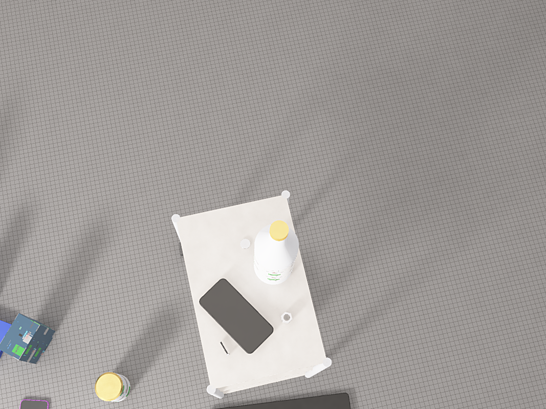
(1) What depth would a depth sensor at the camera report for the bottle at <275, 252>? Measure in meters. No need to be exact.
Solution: 1.3 meters
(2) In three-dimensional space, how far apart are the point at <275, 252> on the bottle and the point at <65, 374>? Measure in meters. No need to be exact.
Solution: 0.9 meters
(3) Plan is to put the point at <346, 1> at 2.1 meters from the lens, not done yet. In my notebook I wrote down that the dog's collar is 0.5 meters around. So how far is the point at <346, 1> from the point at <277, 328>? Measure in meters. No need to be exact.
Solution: 1.1 meters
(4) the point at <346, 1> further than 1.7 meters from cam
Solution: Yes
